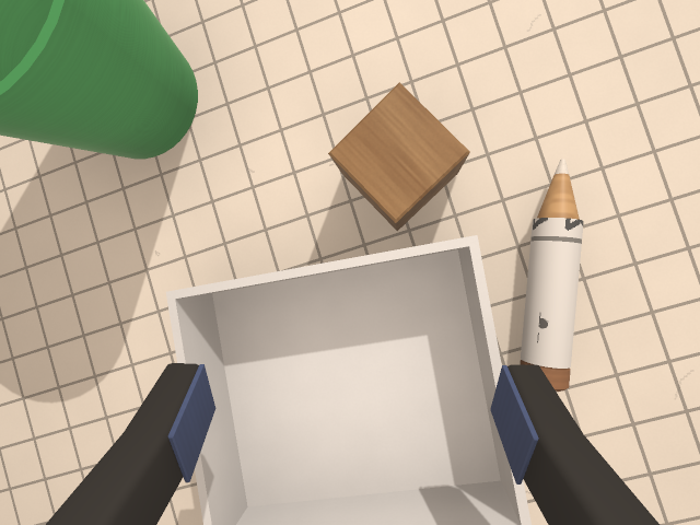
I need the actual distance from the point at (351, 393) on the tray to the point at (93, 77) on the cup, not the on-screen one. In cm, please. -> 14.1 cm
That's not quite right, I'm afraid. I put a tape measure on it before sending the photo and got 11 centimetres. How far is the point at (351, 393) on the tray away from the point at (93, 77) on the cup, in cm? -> 11 cm
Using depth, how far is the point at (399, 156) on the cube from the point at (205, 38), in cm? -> 8.9 cm
